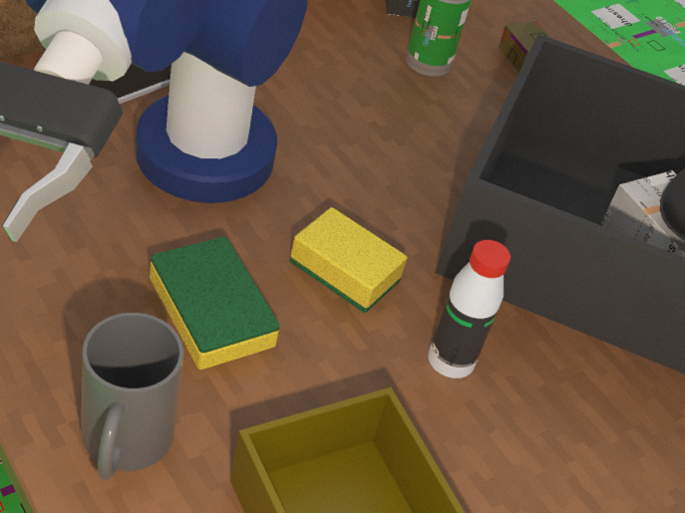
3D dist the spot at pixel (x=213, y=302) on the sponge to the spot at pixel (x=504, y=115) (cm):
32.8
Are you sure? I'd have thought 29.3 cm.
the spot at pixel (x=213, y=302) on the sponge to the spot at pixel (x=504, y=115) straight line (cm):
32.8
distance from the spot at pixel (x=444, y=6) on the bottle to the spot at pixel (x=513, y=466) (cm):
52.6
